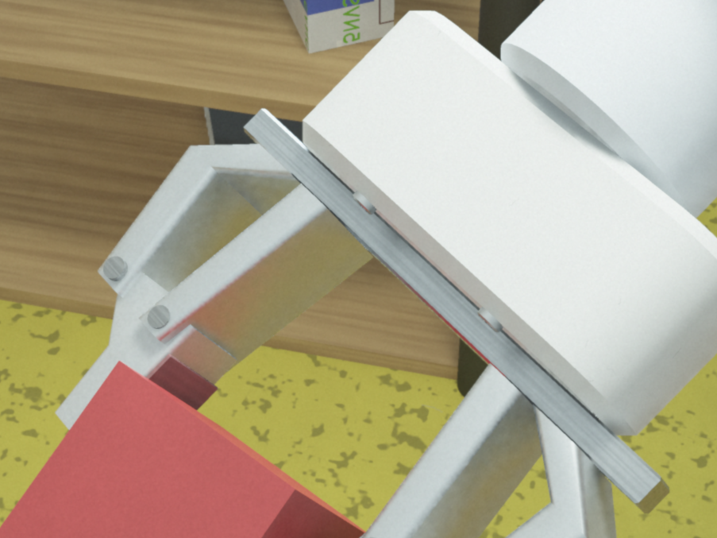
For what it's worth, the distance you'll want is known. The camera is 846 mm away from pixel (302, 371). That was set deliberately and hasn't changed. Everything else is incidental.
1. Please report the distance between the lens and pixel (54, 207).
The distance from the camera to pixel (54, 207) is 911 mm.
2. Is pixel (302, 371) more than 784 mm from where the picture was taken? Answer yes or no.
Yes.
